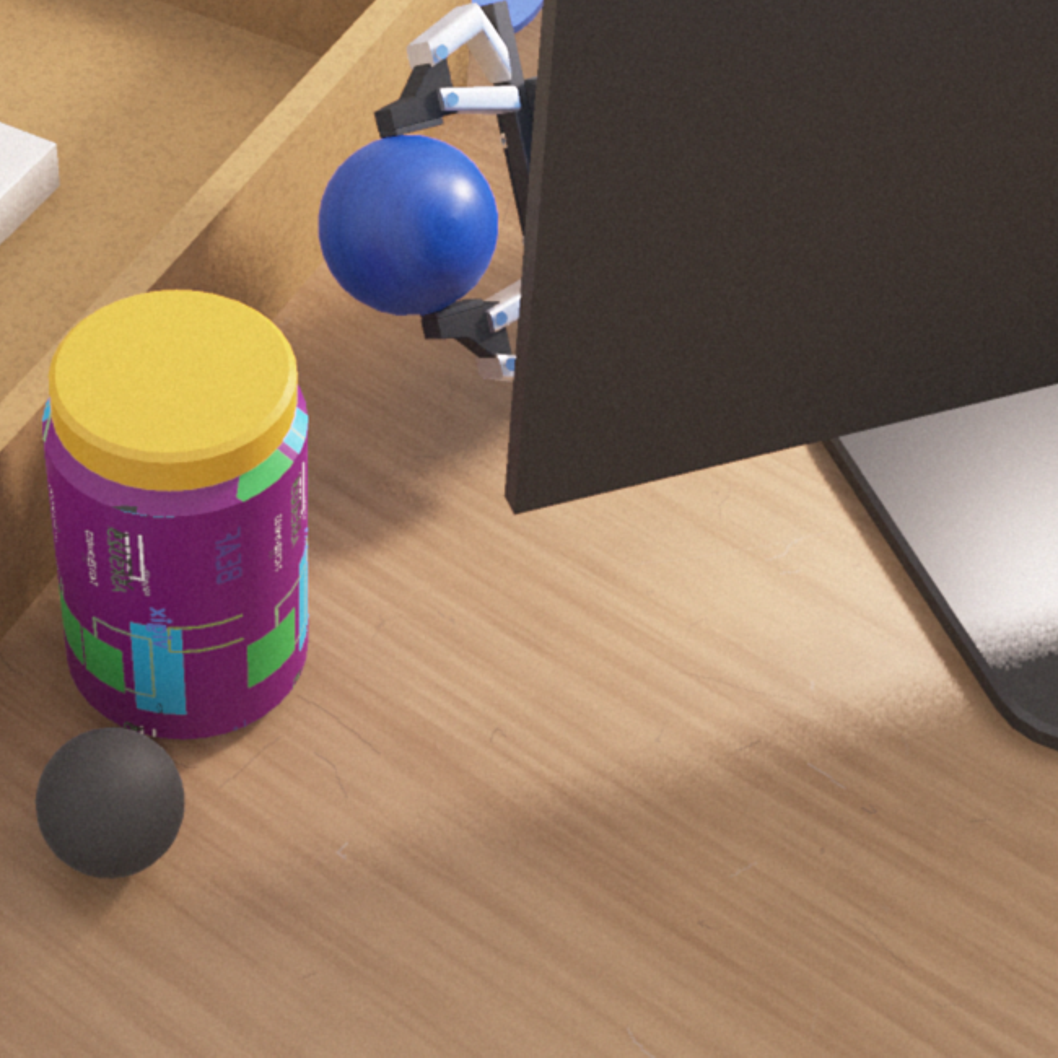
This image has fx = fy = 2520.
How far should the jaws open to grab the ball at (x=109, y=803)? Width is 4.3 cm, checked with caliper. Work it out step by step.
True size = 4.3 cm, as given
Answer: 4.3 cm
